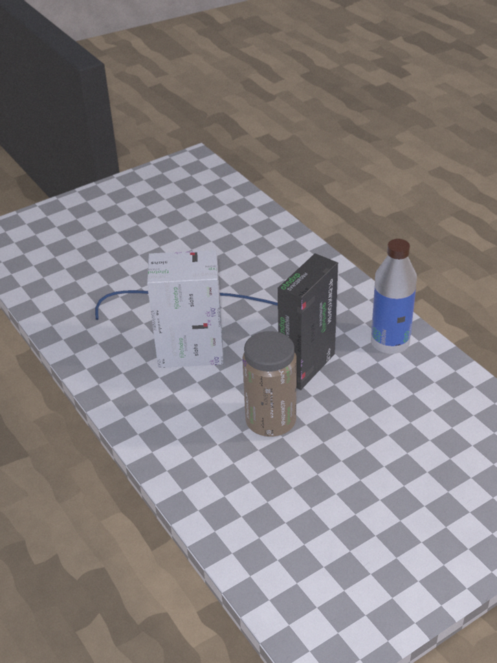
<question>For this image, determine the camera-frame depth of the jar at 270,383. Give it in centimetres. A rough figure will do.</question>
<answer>122</answer>
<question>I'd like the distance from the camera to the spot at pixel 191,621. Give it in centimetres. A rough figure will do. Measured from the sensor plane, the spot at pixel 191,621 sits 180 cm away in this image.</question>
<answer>180</answer>
